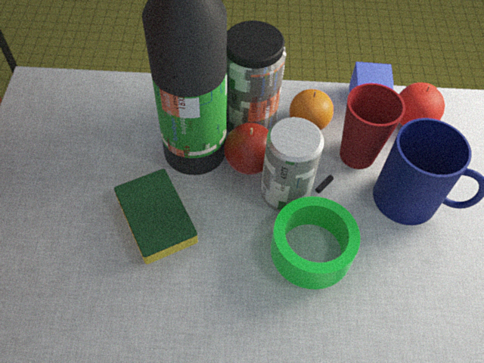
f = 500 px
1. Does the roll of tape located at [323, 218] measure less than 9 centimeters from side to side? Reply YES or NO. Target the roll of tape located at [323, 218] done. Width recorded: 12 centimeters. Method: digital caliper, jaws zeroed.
NO.
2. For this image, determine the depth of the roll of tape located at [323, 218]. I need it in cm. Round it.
77 centimeters.
